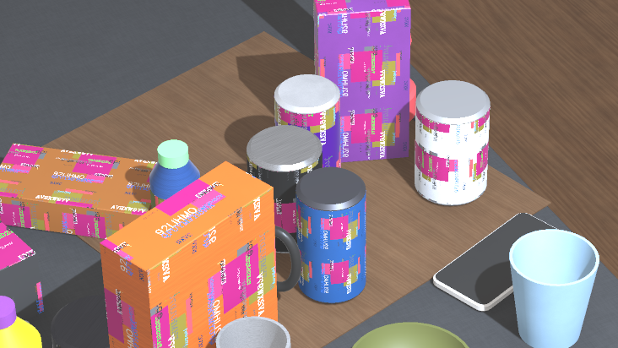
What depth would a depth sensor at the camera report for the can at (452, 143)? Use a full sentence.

The camera sees the can at (452, 143) at a depth of 2.13 meters.

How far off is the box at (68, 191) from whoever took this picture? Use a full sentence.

The box at (68, 191) has a depth from the camera of 2.15 meters.

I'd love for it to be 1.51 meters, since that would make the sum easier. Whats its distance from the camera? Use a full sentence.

The z-distance from the camera to the box at (68, 191) is 2.15 meters.

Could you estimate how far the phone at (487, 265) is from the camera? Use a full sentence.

The phone at (487, 265) has a depth from the camera of 2.09 meters.

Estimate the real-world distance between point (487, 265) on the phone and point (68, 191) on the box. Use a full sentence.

A straight line from point (487, 265) on the phone to point (68, 191) on the box would be 0.43 meters long.

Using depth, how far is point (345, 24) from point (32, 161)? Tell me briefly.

The Euclidean distance from point (345, 24) to point (32, 161) measures 0.35 meters.

